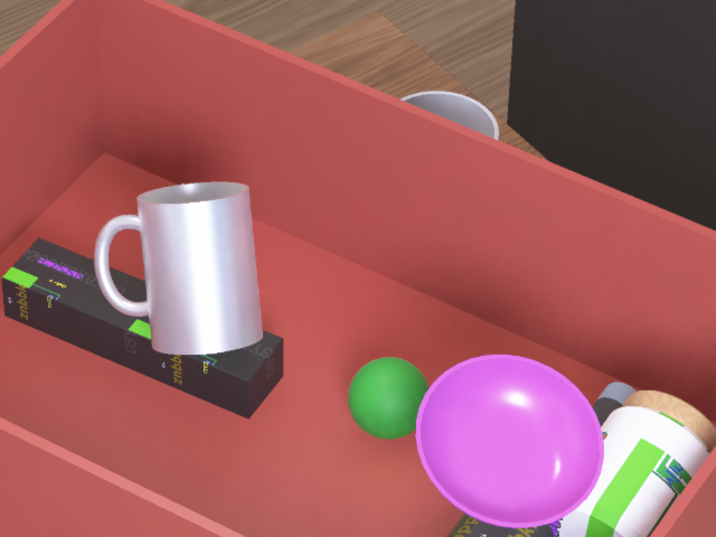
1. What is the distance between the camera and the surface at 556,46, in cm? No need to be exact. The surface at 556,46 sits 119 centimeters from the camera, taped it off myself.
The camera is 119 centimeters from the surface at 556,46.
